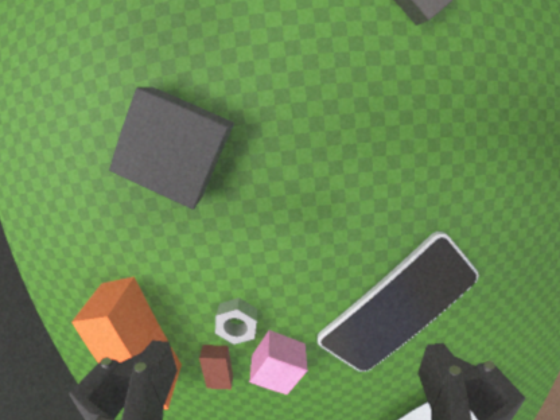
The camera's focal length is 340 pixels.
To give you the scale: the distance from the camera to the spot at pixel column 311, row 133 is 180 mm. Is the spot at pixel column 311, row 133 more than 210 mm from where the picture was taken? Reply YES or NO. NO
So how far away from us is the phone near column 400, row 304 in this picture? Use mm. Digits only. 210
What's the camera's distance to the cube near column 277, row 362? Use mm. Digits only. 200
